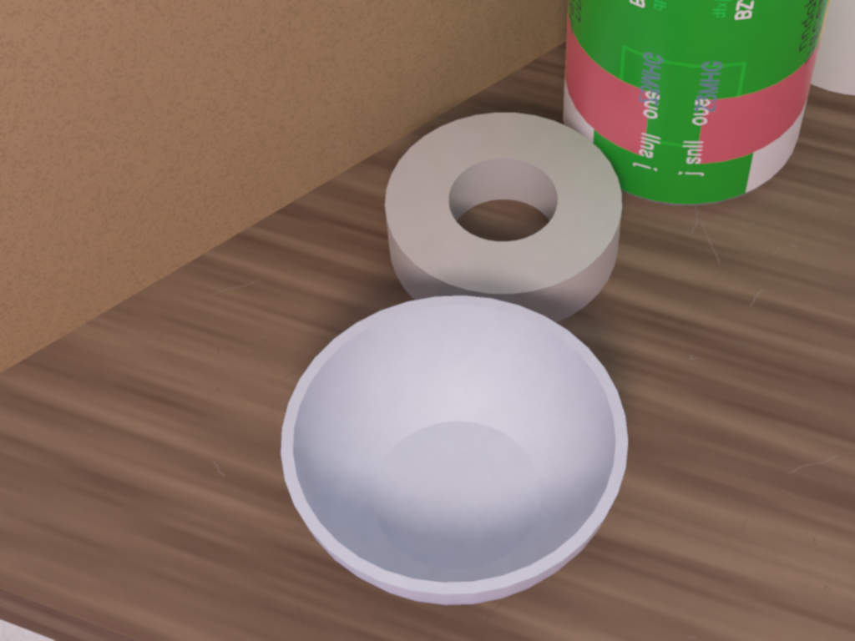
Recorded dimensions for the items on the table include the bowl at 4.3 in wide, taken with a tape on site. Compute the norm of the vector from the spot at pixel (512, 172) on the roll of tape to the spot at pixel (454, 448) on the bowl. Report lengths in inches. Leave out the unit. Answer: 4.7
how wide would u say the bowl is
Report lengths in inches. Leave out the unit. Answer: 4.3
